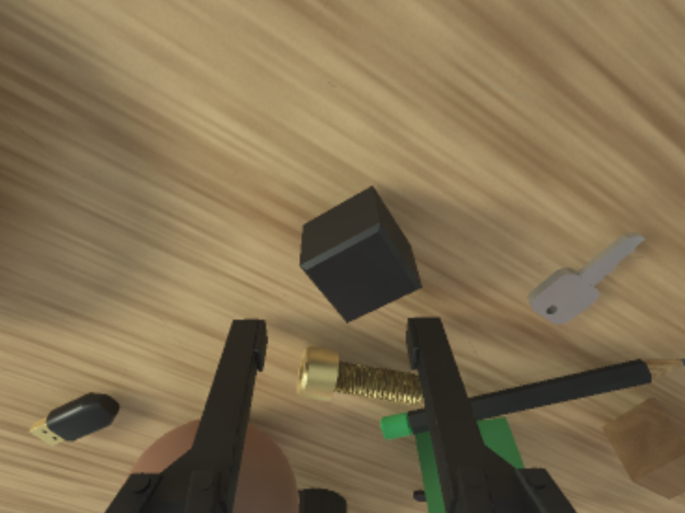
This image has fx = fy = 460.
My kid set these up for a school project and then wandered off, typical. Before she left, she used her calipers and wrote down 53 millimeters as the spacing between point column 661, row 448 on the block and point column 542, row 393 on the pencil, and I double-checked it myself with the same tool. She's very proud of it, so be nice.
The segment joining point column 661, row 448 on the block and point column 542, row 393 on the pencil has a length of 53 millimeters.
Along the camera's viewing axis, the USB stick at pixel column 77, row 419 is 177 millimeters out.
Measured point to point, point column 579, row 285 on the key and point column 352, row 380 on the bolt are 85 millimeters apart.
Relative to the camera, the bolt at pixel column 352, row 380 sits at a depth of 165 millimeters.
